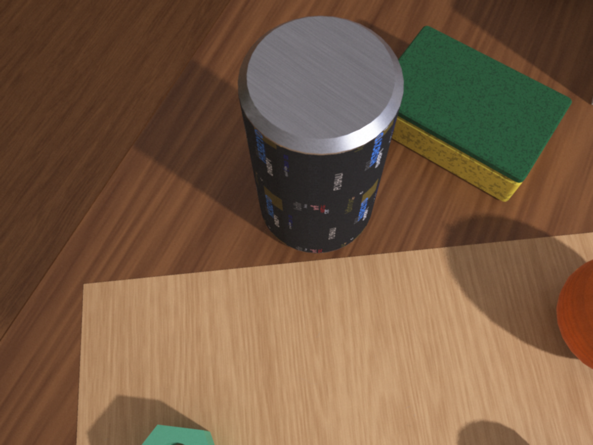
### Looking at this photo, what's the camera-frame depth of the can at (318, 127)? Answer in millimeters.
around 211 mm

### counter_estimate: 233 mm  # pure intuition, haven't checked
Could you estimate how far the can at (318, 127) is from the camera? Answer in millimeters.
around 211 mm

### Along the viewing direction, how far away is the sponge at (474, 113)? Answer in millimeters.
around 317 mm

